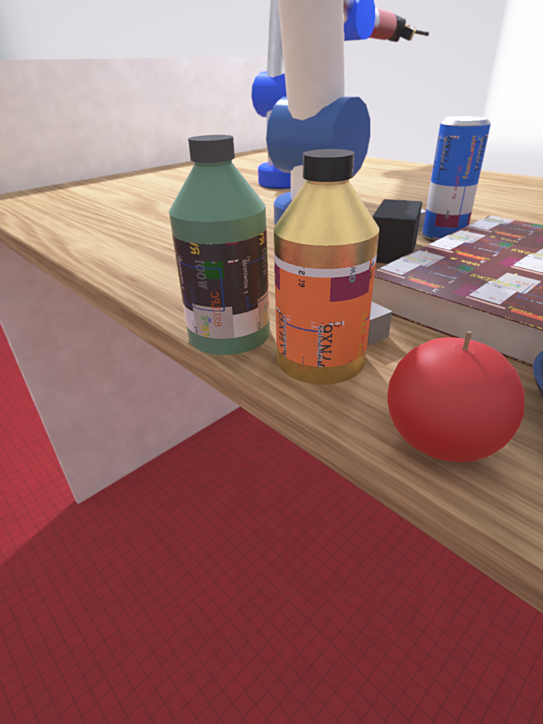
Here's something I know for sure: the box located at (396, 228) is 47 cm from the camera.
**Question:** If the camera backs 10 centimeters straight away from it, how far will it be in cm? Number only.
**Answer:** 57

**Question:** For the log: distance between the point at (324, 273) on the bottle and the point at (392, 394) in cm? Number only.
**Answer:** 8.2

